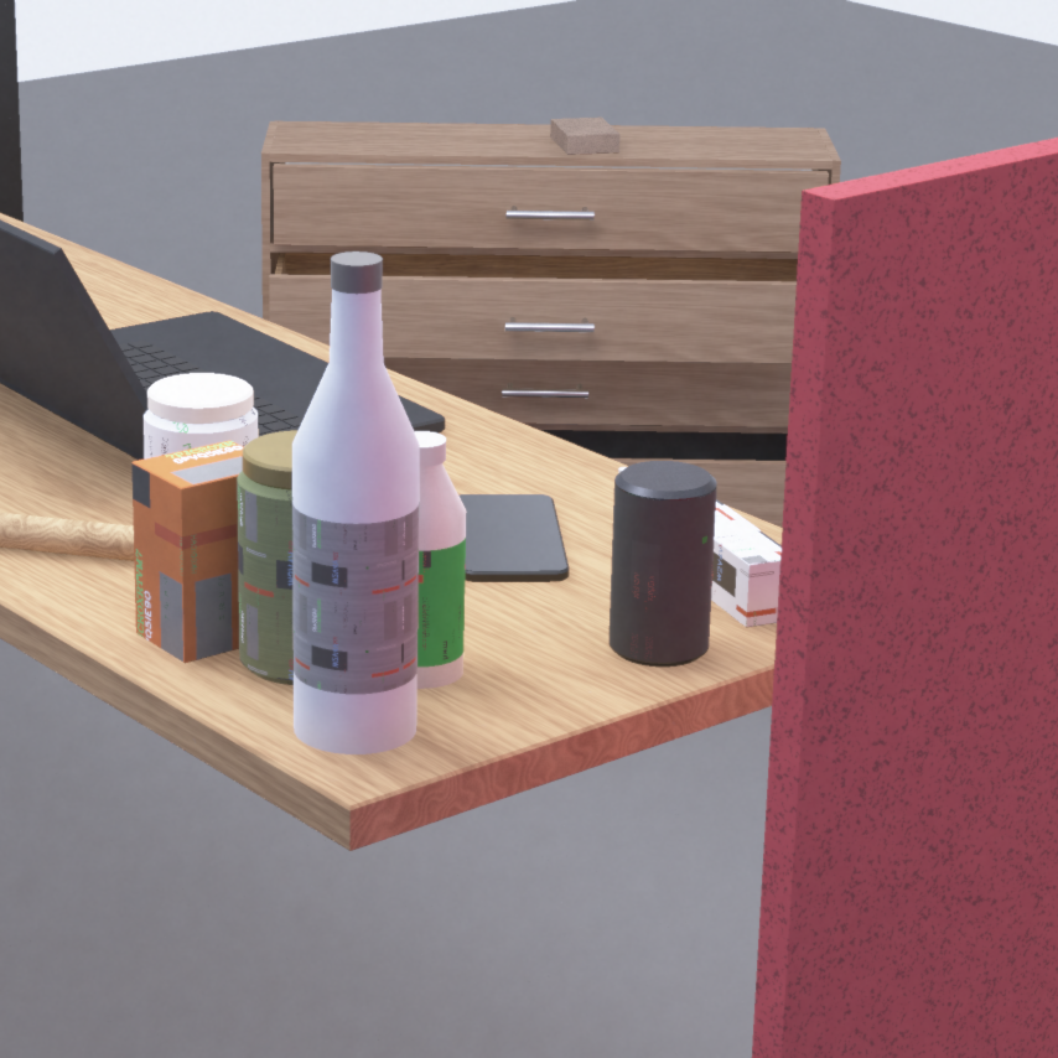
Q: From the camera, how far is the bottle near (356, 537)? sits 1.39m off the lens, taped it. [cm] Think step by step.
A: Distance from the camera ≈ 139.0 cm (from the question)
Answer: 139.0 cm
